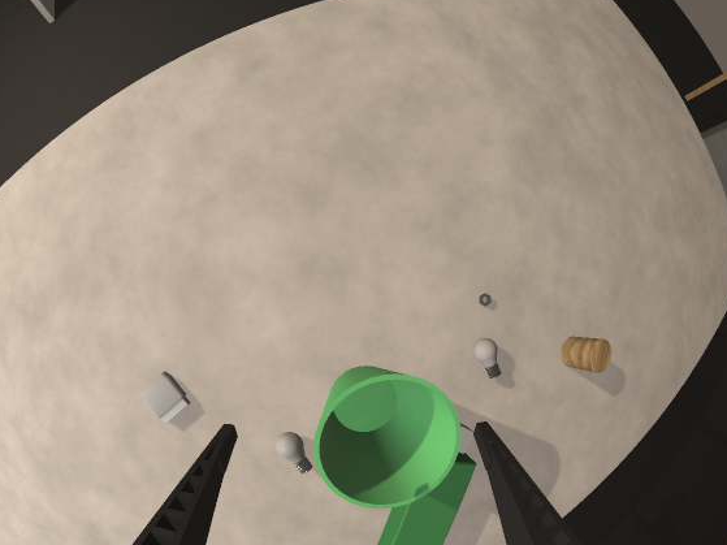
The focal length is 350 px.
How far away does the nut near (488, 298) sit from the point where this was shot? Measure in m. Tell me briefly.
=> Close to 0.294 meters.
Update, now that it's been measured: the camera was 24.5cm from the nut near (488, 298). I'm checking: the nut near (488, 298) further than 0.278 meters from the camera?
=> No.
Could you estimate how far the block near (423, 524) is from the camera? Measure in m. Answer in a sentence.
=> It's 0.198 meters away.
